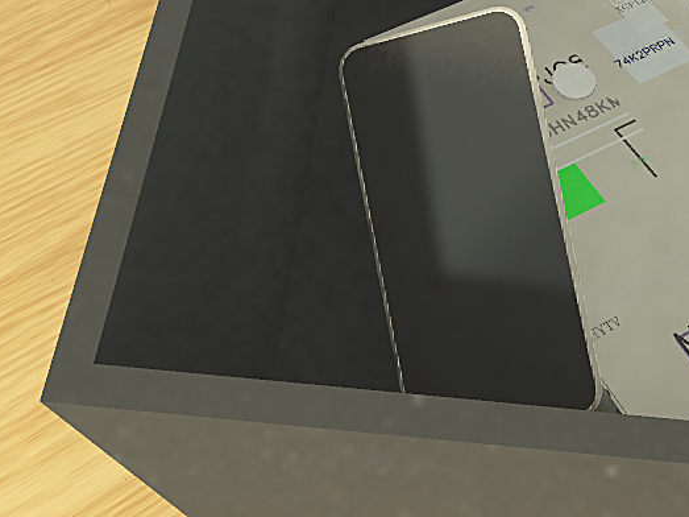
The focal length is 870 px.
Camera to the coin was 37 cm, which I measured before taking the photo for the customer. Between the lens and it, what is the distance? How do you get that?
Depth ≈ 37.0 cm (given)
There's nothing to calculate: the depth is 37.0 cm.
